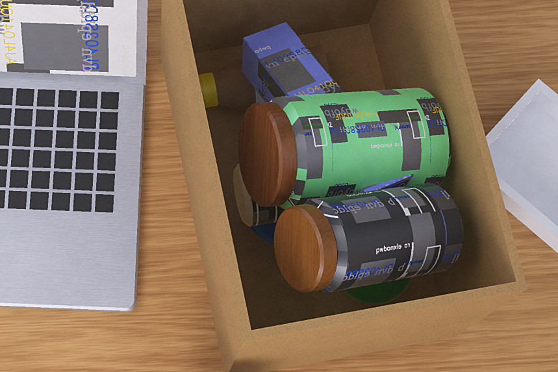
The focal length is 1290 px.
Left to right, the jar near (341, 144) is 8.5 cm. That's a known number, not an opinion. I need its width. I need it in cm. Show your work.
Physical size = 8.5 cm, as given
There's nothing to calculate: the width is 8.5 cm.
